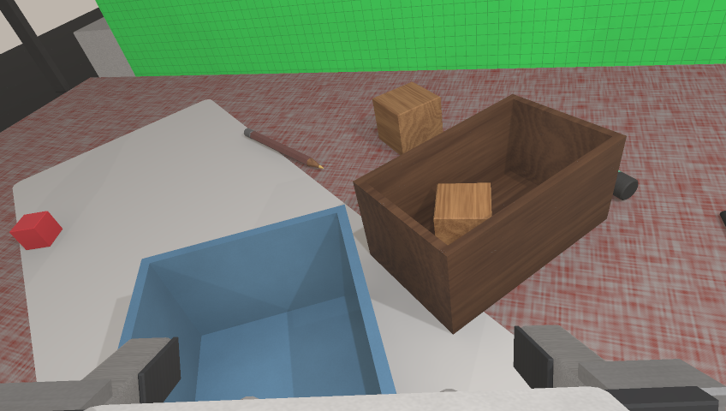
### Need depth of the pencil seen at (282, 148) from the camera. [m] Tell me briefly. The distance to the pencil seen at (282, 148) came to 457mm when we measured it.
It's 0.457 metres.

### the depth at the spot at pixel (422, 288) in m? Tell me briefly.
That's 0.276 metres.

